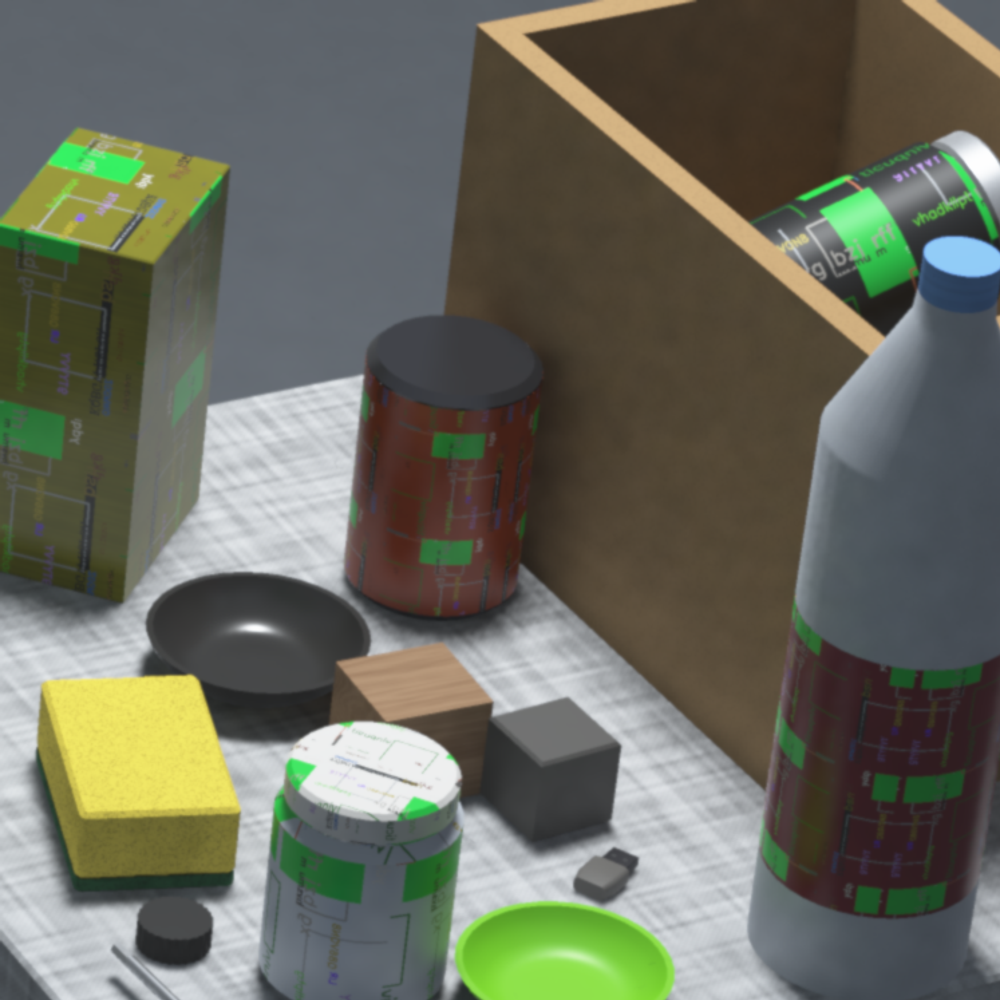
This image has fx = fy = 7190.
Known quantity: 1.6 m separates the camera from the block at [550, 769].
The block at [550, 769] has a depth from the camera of 1.6 m.
